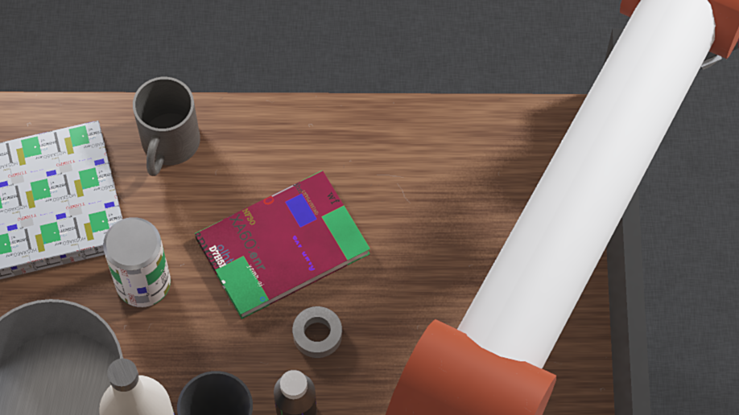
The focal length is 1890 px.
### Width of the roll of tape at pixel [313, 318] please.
0.06 m

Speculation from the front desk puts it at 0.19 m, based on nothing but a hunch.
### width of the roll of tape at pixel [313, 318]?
0.06 m

